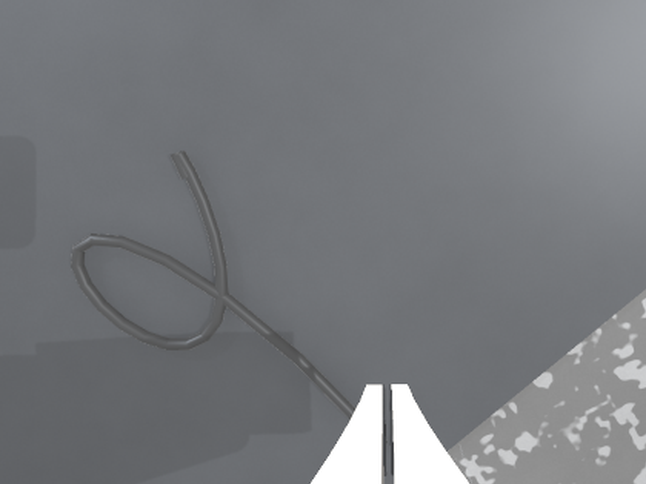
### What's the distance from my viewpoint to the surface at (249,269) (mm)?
about 199 mm

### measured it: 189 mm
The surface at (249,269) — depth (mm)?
189 mm

